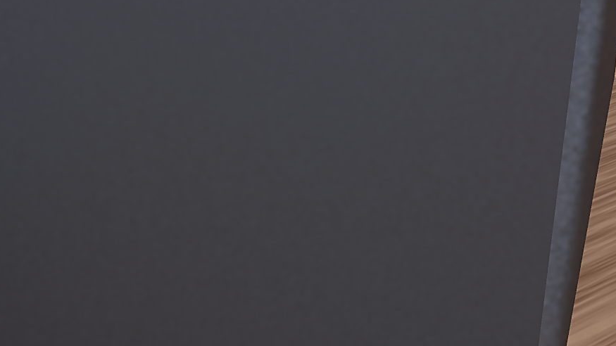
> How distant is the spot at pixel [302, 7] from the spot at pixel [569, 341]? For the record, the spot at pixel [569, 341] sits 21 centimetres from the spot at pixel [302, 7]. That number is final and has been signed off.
21 centimetres
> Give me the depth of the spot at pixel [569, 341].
33.5 centimetres
